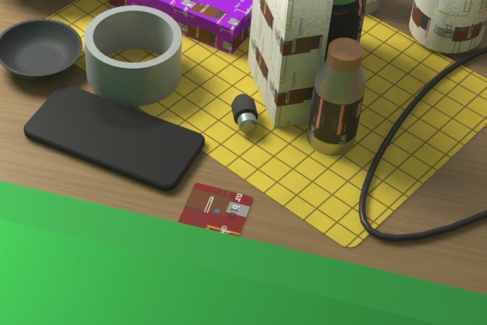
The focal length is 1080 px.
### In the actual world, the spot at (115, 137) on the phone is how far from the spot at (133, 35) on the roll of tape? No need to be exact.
~5 in

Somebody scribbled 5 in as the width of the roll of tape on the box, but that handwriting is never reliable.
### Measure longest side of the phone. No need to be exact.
~6 in

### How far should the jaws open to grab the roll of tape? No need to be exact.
~4 in

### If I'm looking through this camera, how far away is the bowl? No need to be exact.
~42 in

